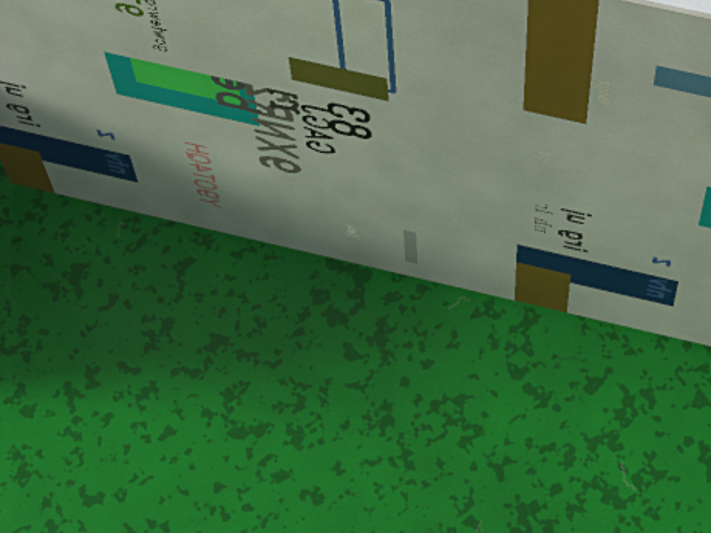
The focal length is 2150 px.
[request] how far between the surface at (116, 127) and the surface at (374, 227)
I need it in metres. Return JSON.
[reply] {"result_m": 0.081}
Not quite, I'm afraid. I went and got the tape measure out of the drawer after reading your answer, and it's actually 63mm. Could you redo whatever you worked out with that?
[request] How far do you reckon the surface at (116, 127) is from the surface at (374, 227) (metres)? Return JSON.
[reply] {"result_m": 0.063}
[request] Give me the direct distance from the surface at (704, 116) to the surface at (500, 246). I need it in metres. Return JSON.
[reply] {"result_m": 0.089}
